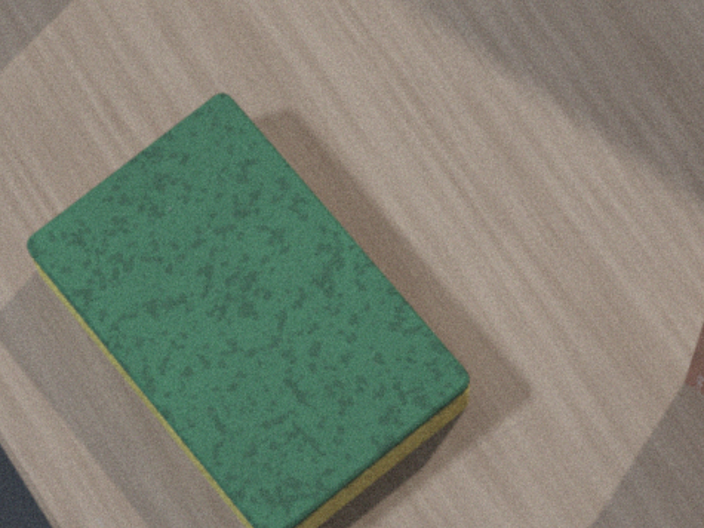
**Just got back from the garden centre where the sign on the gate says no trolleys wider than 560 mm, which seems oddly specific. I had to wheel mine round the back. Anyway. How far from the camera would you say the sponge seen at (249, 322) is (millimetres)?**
740

